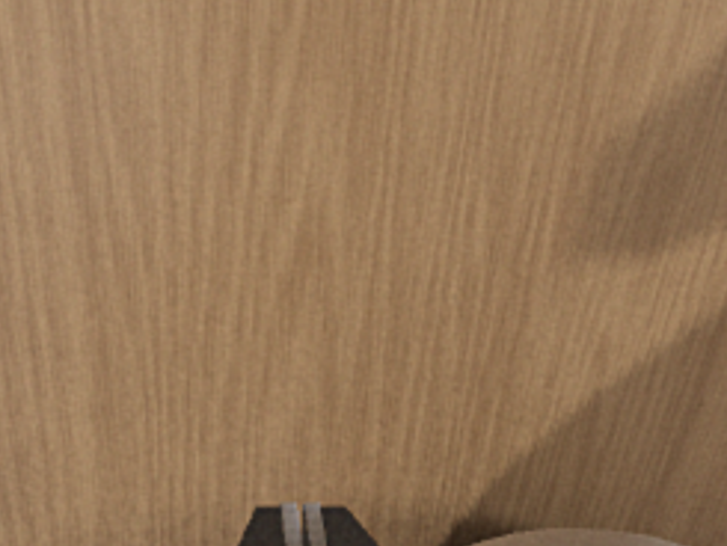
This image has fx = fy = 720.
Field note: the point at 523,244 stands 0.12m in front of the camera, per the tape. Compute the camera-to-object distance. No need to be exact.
0.12m
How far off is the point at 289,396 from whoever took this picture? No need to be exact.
0.12m
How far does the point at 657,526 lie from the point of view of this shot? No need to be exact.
0.15m
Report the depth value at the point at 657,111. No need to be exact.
0.12m
